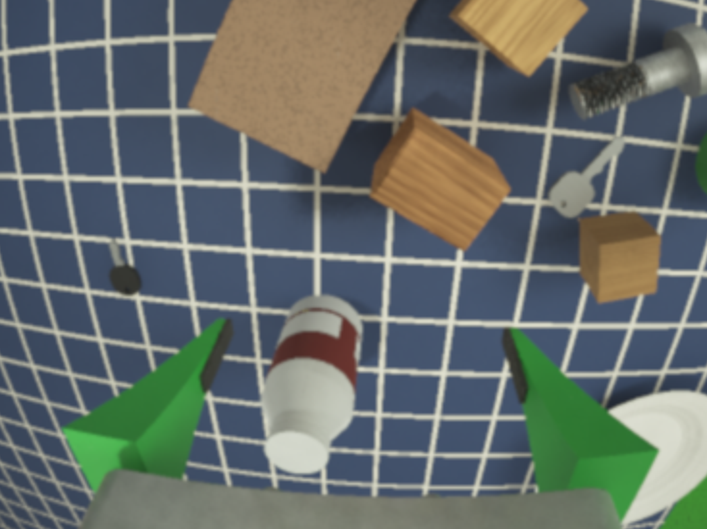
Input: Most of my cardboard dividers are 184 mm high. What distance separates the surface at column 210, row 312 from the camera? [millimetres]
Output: It's 329 mm away.
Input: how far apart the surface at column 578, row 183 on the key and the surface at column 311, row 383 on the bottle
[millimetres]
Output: I get 179 mm.
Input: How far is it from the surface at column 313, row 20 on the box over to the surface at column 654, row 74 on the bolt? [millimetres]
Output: About 165 mm.
